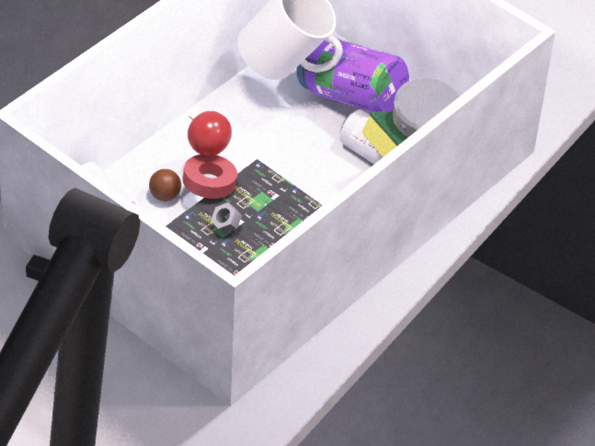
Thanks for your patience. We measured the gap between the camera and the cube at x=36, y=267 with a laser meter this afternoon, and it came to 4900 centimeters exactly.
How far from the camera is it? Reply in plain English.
I think there's been a mix-up: it looks like 277 centimeters, not 4900 centimeters.
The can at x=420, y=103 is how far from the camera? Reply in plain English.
The camera is 282 centimeters from the can at x=420, y=103.
